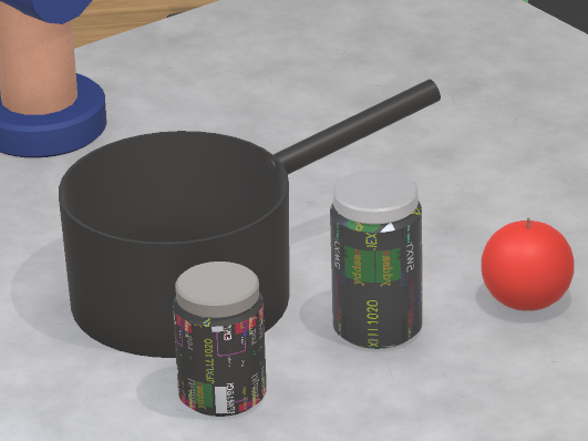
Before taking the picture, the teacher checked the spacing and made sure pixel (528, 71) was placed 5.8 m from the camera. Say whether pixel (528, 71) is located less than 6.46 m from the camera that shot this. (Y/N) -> Y.
